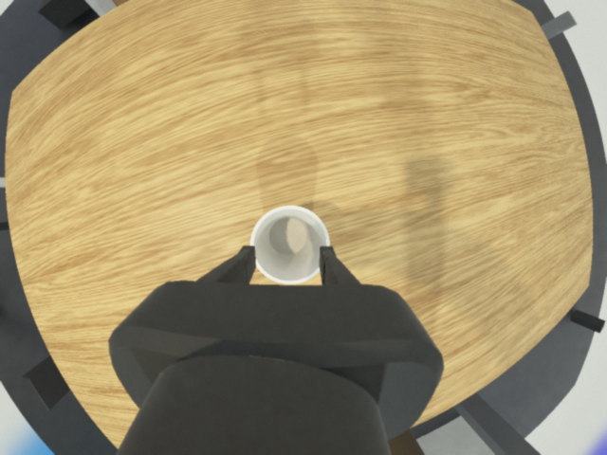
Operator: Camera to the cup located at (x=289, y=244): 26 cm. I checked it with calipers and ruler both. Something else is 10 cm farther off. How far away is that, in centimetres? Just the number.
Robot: 36
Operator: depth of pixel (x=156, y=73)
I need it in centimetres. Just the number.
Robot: 22.9
